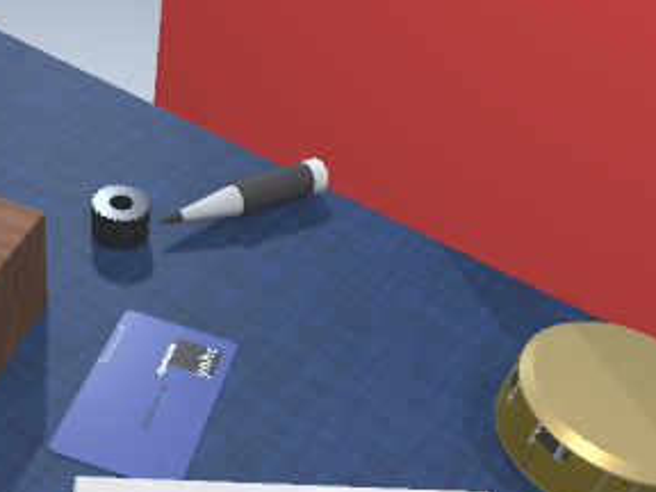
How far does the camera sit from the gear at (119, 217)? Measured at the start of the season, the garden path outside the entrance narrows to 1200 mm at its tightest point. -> The gear at (119, 217) sits about 395 mm away.
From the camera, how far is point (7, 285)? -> Around 315 mm.
